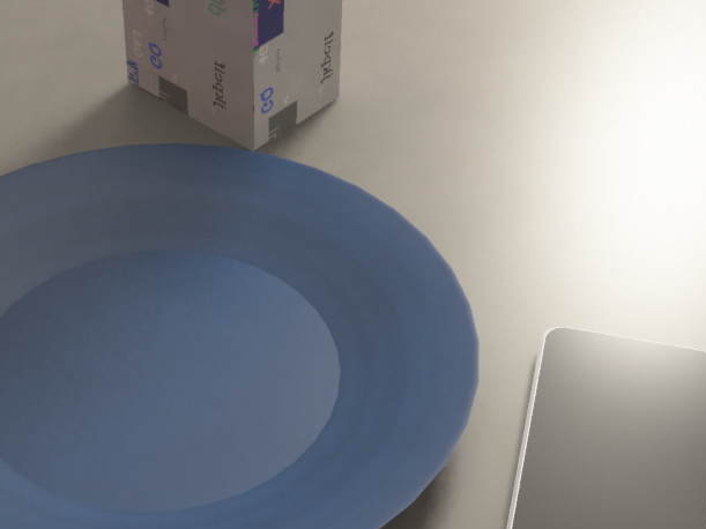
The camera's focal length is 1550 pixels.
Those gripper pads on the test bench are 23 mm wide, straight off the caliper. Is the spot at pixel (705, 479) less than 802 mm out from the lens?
yes
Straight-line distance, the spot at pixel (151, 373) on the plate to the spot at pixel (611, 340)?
I get 193 mm.
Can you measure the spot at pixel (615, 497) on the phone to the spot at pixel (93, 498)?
Close to 199 mm.
